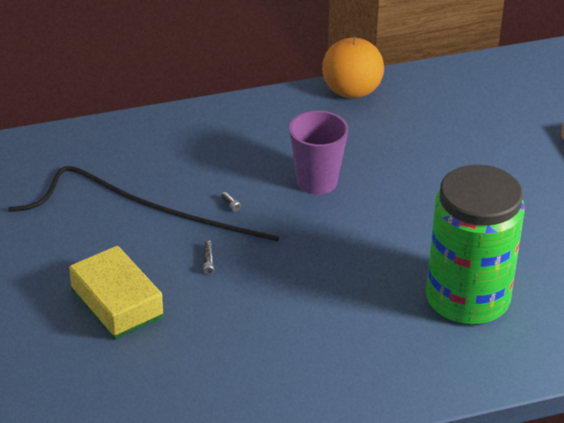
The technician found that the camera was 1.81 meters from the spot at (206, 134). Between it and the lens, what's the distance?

1.81 meters

